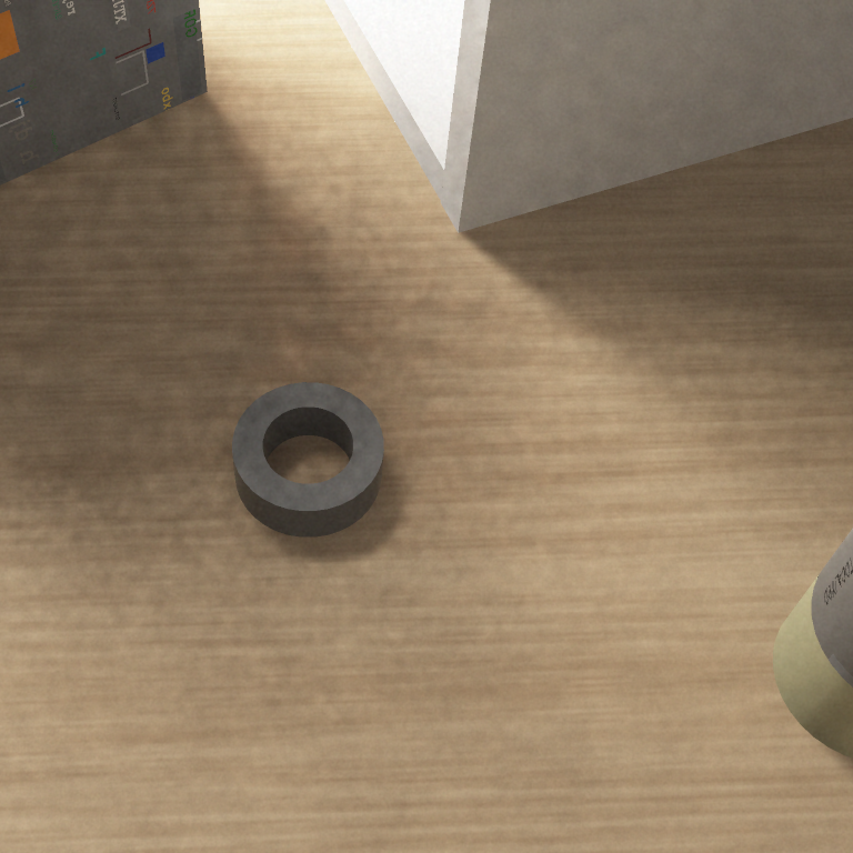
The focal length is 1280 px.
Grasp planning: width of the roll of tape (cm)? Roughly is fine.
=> Approximately 5 cm.
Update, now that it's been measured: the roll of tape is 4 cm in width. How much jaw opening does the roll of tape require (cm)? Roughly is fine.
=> 4 cm
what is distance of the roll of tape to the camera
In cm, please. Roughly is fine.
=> Depth: 36 cm.
